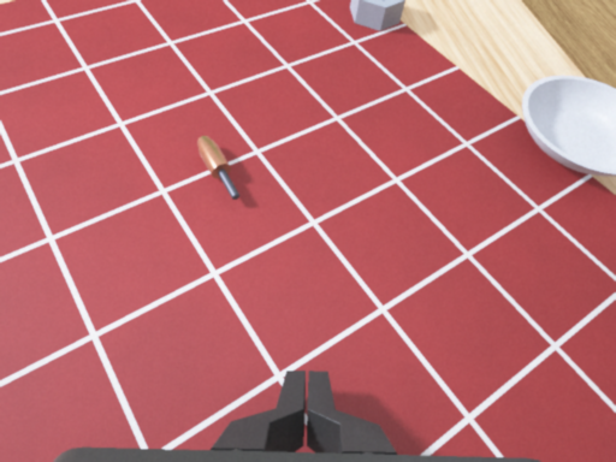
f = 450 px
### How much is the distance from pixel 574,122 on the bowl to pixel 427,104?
87mm

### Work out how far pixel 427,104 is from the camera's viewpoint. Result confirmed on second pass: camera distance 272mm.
272mm

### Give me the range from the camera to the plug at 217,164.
219mm

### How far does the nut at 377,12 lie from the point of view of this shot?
300mm

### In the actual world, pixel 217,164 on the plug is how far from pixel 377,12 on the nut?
165mm

